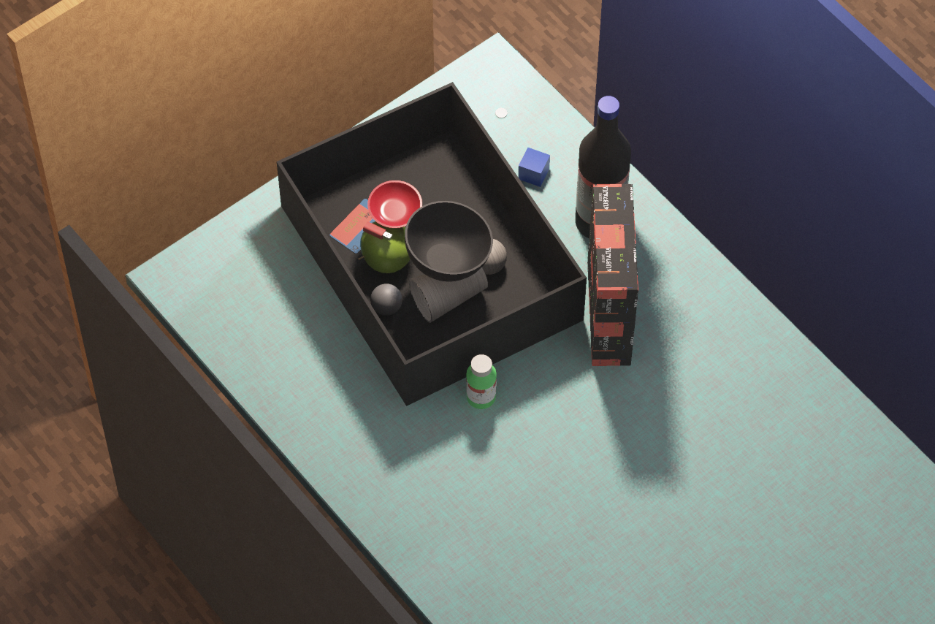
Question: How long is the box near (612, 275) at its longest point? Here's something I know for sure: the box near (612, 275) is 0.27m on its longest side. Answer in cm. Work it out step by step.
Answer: Actual size = 27.0 cm (given)
No estimate is needed, so the answer is 27.0 cm.
